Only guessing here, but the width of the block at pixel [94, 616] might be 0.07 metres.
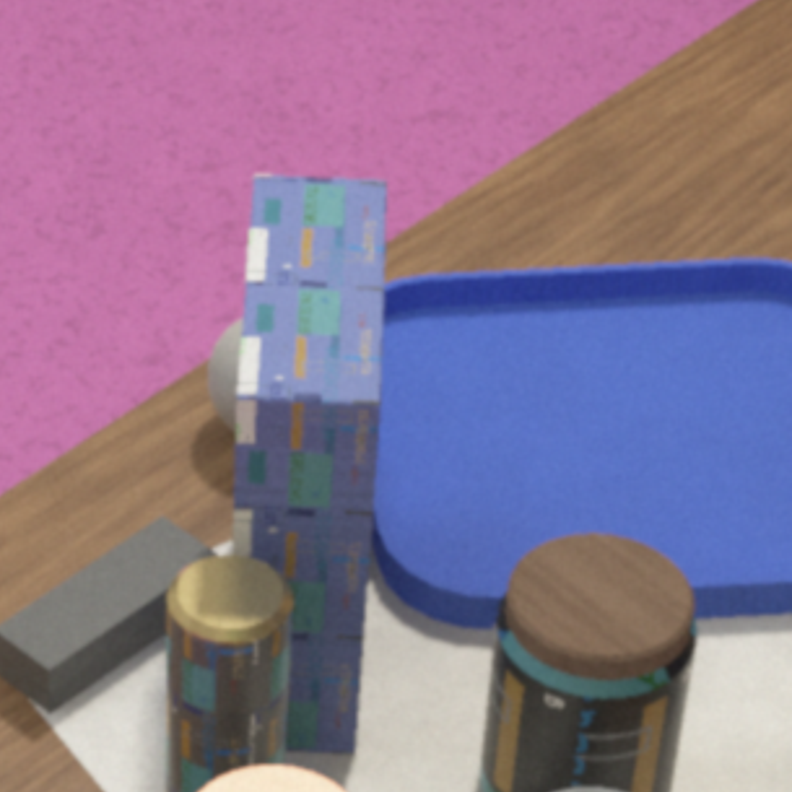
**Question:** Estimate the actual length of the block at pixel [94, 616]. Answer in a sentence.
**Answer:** The longest visible dimension of the block at pixel [94, 616] is 0.12 metres.

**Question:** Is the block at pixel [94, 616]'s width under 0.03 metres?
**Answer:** No.

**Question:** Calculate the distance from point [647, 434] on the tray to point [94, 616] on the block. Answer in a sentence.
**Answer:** In the real scene, point [647, 434] on the tray and point [94, 616] on the block are separated by 0.32 metres, point to point.

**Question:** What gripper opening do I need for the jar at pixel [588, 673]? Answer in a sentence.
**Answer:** In reality, the jar at pixel [588, 673] is 0.08 metres wide.

